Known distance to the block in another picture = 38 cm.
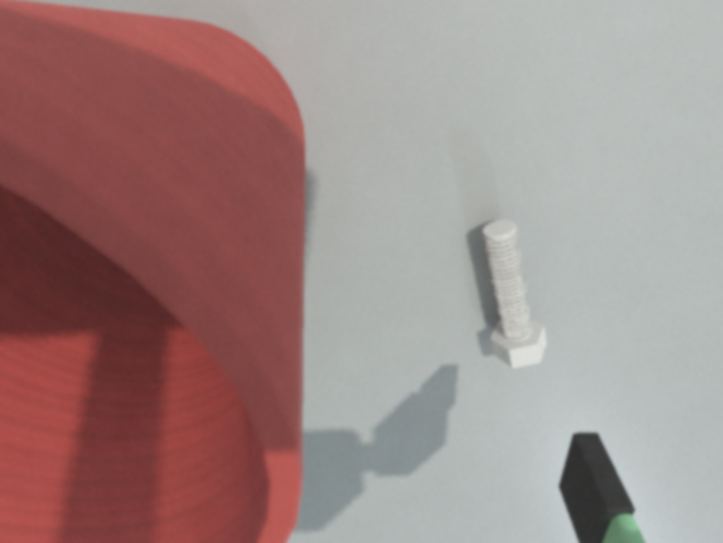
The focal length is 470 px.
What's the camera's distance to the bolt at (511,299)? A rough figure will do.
14 cm, roughly.

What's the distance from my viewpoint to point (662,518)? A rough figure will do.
The depth is 23 cm.

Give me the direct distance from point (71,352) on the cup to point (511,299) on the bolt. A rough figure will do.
Around 11 cm.

